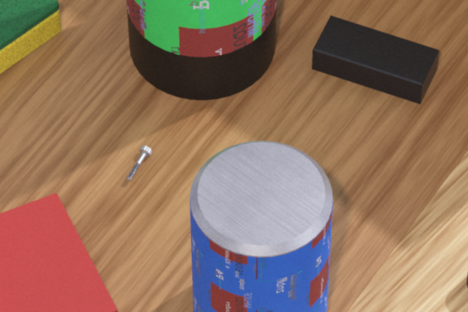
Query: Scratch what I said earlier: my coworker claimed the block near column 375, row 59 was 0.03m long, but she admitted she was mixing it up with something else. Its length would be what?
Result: Maybe 0.07m.
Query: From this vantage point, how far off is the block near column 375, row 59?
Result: Roughly 1.38m.
